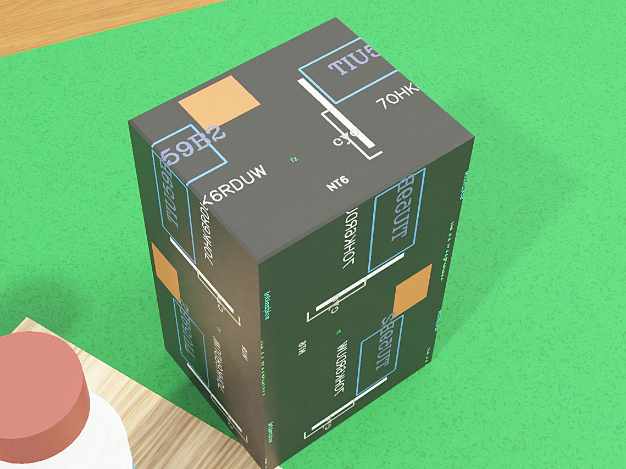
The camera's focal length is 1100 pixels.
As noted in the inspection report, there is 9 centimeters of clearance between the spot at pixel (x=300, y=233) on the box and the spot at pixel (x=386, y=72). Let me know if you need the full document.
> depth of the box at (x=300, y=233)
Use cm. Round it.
39
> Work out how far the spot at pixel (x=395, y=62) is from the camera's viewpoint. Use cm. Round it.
69
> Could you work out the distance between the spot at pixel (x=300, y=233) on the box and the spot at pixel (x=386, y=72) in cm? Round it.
9
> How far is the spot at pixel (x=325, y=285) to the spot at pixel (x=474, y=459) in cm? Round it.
15
